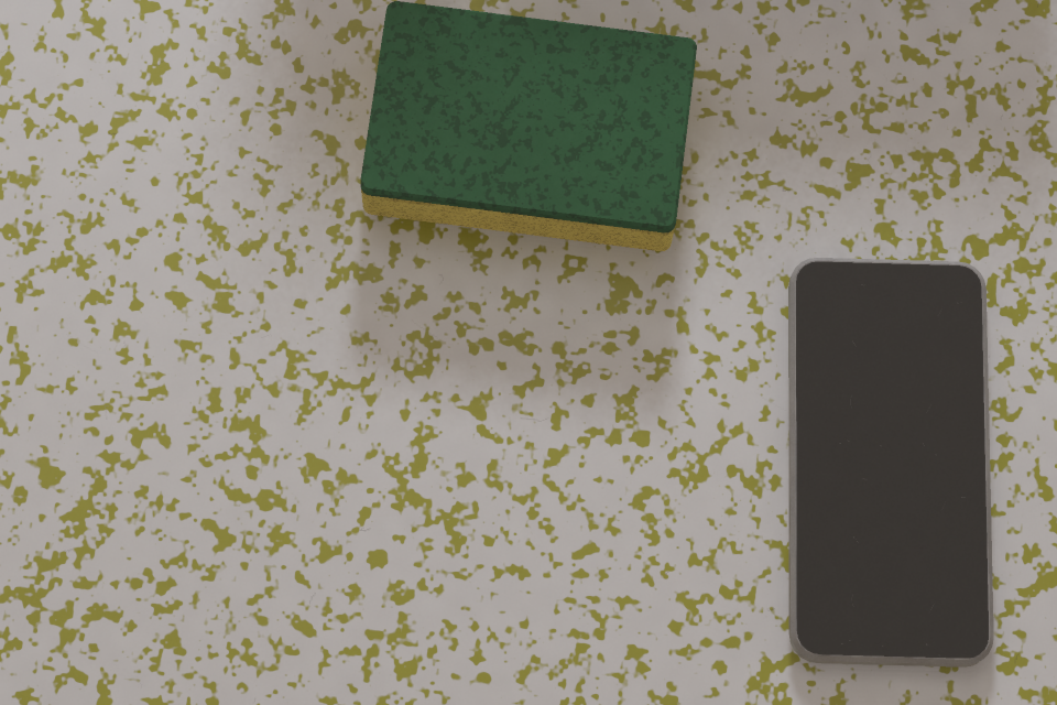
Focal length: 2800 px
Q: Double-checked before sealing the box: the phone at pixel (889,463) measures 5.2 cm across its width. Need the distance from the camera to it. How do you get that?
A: True size ≈ 5.2 cm (from the question)
Opposite edges: (789, 463), (989, 461)
Size in pixels = √((989 − 789)² + (463 − 461)²) = 200 px
Distance = focal length × true size ÷ size in pixels = 2800 × 5.2 ÷ 200 = 72.8 cm
